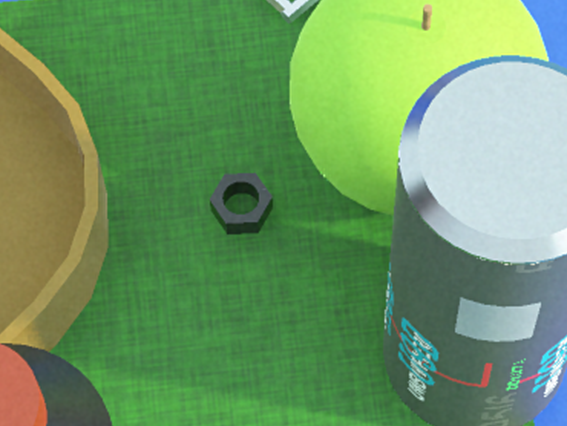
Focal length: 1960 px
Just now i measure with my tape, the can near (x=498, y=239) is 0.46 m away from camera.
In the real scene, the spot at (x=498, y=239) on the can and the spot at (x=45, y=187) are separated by 0.205 m, point to point.
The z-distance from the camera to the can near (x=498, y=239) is 0.46 m.
